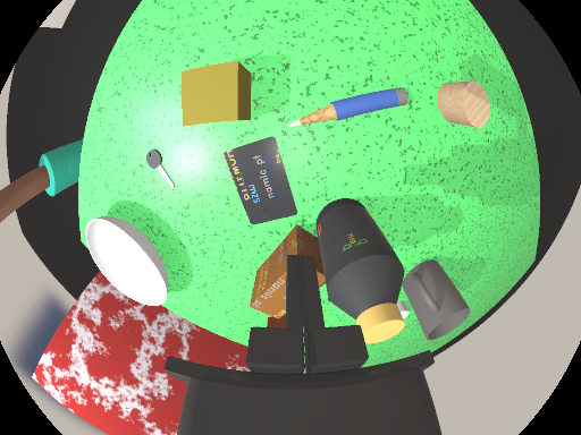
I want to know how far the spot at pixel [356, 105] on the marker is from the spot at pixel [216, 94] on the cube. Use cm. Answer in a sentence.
I'd say 11.2 centimeters.
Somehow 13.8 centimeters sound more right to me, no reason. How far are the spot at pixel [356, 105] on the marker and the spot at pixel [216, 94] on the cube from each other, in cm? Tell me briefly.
About 11.2 centimeters.
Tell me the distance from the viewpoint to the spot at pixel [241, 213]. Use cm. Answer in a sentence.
It's roughly 21.1 centimeters from the lens.
